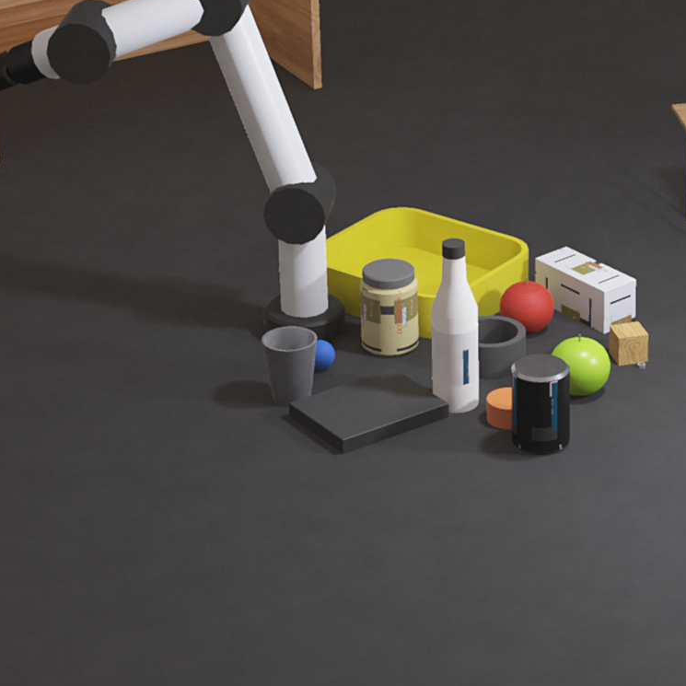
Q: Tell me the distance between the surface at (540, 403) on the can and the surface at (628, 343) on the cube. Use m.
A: about 0.28m
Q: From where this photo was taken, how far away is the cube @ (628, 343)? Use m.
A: about 3.97m
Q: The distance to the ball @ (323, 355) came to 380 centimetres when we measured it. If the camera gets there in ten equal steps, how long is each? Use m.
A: 0.38m
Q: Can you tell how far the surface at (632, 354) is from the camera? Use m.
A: about 3.81m
